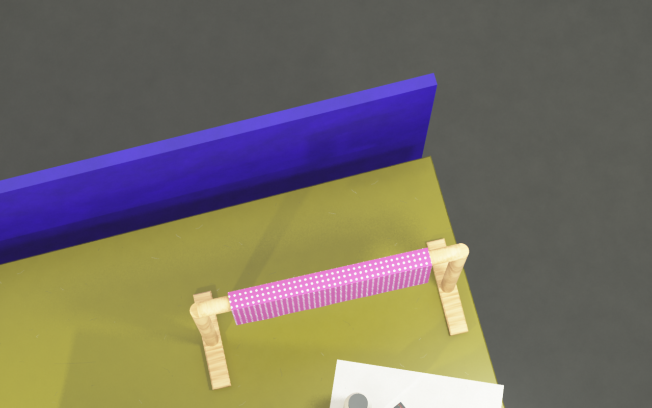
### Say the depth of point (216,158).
2.26 m

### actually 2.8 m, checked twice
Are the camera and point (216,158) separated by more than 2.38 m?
yep

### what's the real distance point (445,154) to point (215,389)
1.42 m

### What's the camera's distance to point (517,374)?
3.84 m

